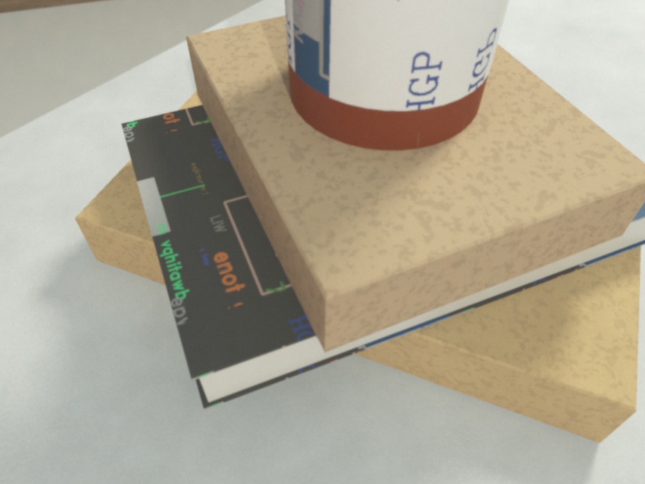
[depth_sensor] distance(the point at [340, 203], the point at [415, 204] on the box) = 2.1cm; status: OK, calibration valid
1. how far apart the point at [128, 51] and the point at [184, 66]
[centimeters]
171.4cm
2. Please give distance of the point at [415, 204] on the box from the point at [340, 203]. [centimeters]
2.1cm
